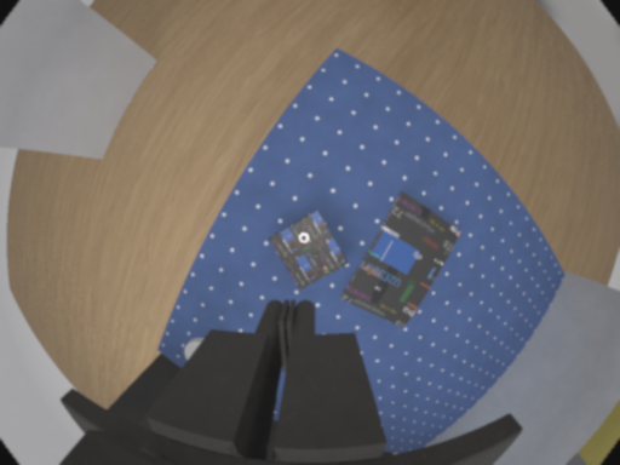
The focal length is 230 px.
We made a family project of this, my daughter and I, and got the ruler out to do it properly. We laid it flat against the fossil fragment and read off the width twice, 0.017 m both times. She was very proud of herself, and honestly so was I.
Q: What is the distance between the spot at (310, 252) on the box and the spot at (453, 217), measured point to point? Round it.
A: 0.27 m
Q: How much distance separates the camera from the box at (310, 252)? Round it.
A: 0.35 m
